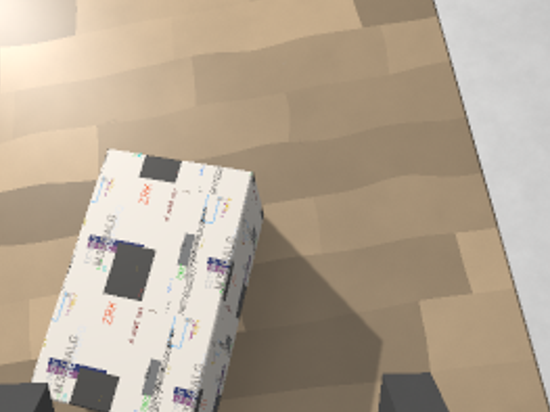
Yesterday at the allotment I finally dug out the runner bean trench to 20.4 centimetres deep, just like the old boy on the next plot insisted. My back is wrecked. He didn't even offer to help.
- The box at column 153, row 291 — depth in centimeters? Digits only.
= 22.5
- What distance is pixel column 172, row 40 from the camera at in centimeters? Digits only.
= 34.3
